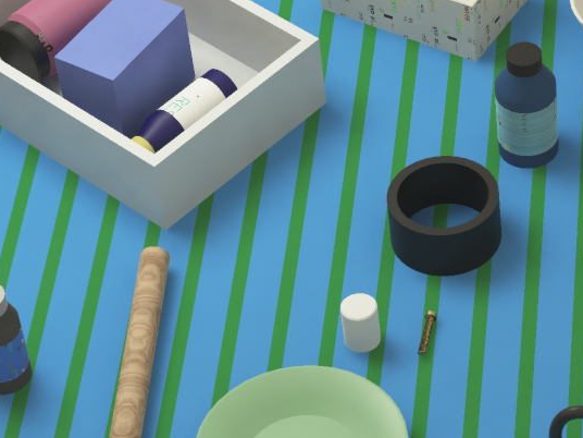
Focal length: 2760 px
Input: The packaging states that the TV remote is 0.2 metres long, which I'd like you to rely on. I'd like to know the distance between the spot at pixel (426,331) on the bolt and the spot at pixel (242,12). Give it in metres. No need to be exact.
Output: Around 0.4 metres, point to point.
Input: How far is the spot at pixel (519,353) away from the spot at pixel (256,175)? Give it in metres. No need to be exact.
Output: Roughly 0.3 metres.
